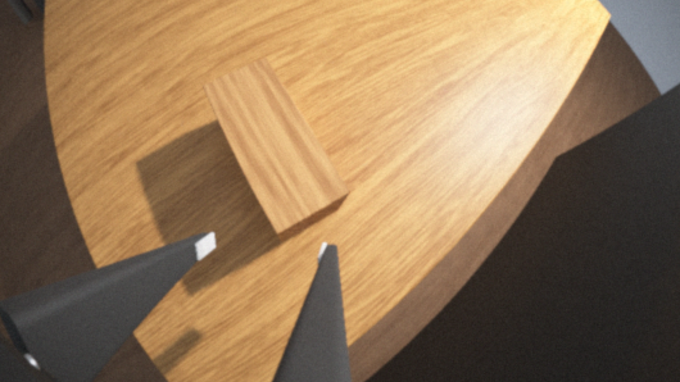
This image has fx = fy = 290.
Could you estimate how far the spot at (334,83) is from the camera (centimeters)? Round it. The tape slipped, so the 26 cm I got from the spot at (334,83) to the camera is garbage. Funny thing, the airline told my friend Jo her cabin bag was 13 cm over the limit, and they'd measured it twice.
27

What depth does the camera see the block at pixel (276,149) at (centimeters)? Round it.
18

